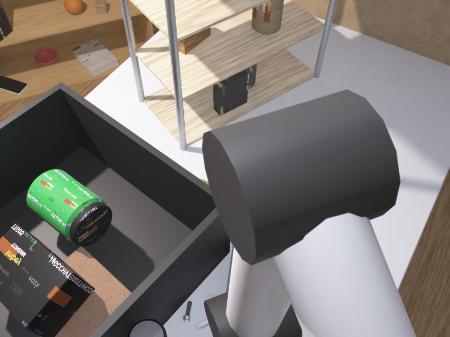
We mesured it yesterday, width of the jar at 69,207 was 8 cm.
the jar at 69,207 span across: 8 cm.
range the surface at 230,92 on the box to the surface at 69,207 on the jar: 42 cm.
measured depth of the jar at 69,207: 74 cm.
